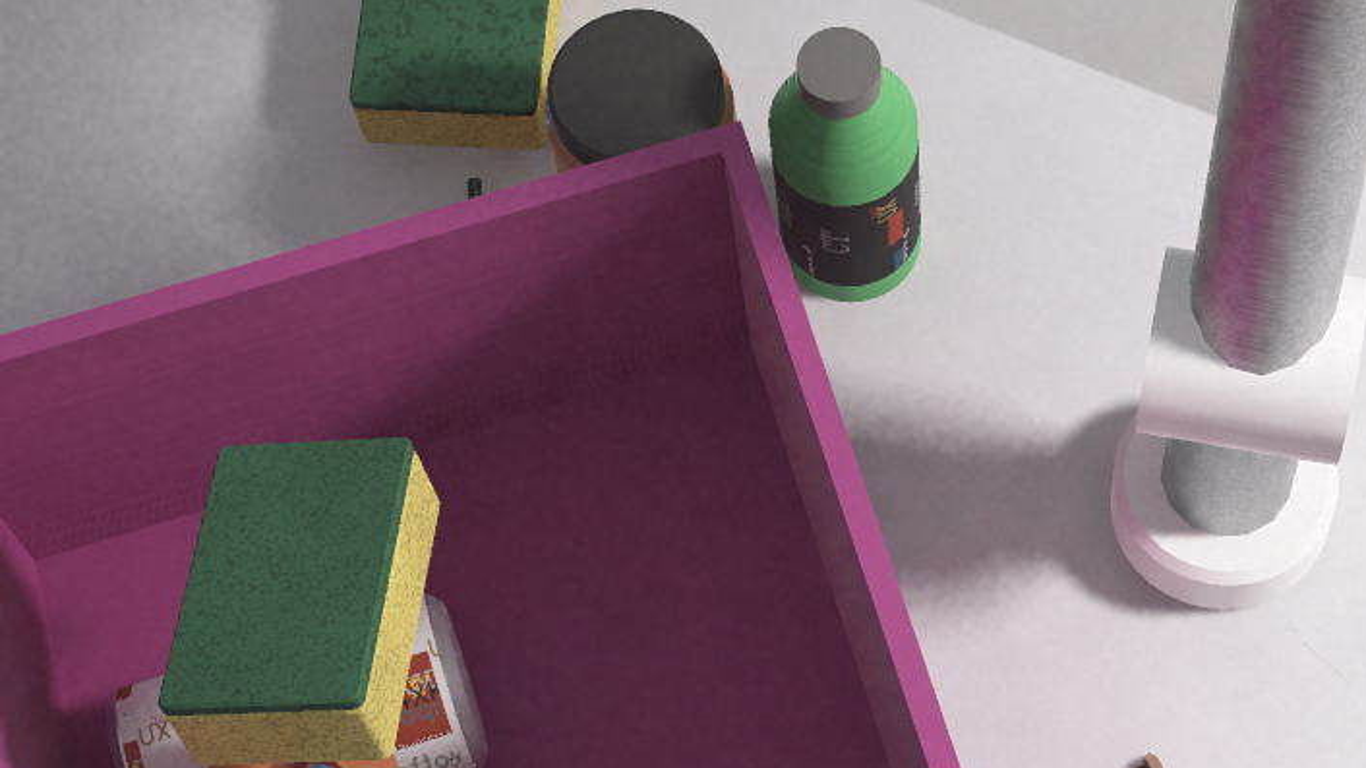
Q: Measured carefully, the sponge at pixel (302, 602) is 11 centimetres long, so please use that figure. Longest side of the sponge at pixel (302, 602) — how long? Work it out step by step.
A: Real span ≈ 11.0 cm (as stated)
There's nothing to calculate: the length is 11.0 cm.
